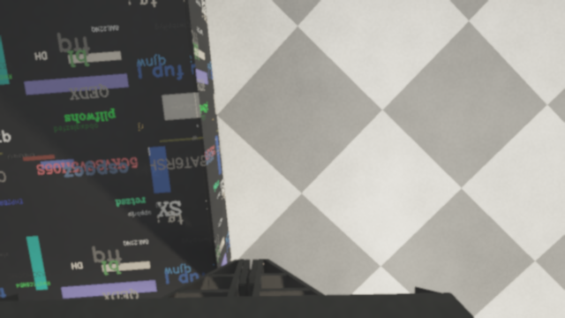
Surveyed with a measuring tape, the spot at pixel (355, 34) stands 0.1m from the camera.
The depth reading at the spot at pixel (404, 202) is 0.11m.
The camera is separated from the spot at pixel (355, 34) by 0.1m.
